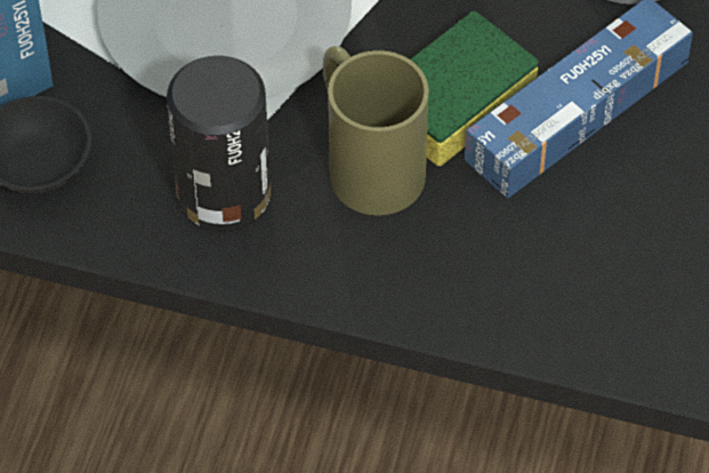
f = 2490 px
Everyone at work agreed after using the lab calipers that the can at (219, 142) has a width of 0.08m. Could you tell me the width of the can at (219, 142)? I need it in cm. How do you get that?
True size ≈ 8.0 cm (from the question)
So the width is 8.0 cm.
